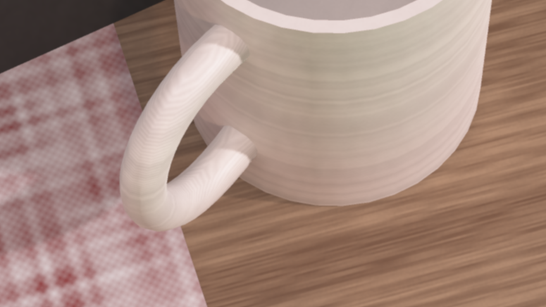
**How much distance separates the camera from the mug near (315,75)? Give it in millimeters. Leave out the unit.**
404

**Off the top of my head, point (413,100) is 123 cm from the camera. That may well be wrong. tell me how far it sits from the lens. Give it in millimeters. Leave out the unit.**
422

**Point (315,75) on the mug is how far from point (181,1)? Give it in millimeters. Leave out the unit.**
35

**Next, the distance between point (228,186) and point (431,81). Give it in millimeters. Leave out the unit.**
54

